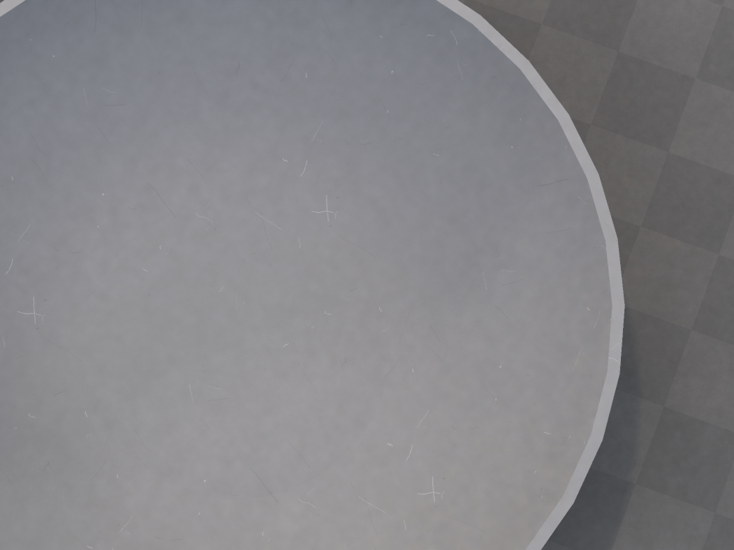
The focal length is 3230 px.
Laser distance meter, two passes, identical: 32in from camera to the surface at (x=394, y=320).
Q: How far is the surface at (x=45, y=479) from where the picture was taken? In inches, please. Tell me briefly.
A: It's 31.5in away.
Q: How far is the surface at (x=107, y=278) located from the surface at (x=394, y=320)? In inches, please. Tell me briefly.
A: 2.9in
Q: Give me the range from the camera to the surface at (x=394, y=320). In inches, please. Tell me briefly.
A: The depth is 32in.
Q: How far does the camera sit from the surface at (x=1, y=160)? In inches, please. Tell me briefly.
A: It's 31.8in away.
